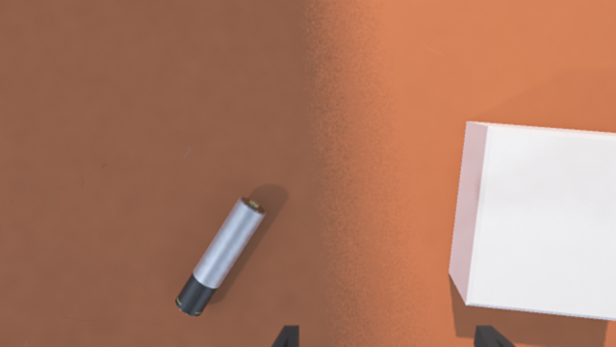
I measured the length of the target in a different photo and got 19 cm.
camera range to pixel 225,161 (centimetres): 19
